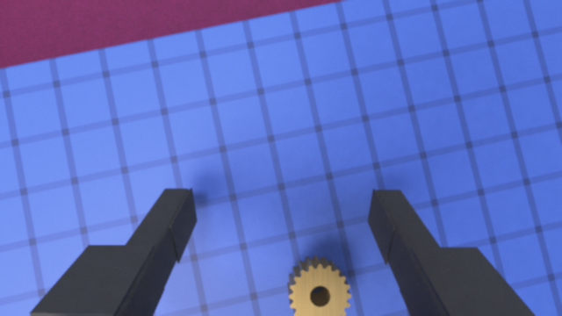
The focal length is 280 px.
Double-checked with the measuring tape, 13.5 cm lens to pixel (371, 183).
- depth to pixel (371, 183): 13.5 cm
